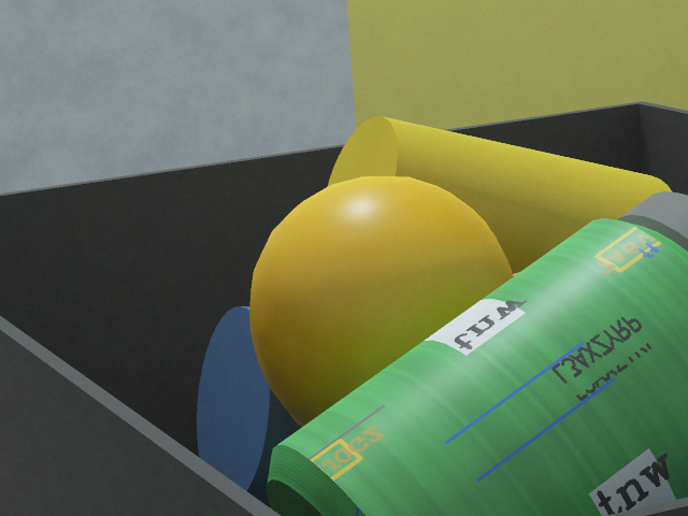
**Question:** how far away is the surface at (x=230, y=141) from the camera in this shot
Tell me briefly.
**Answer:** It's roughly 126.6 inches from the lens.

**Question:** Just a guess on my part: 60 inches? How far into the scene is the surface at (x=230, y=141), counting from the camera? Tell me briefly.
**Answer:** That's 126.6 inches.

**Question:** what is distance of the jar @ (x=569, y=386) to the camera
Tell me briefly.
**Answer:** Roughly 20.6 inches from the viewpoint.

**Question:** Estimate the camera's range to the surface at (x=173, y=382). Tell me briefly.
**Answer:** Roughly 30.8 inches from the viewpoint.

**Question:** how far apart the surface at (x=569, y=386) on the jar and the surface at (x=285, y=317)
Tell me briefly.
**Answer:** Somewhere around 4.4 inches.

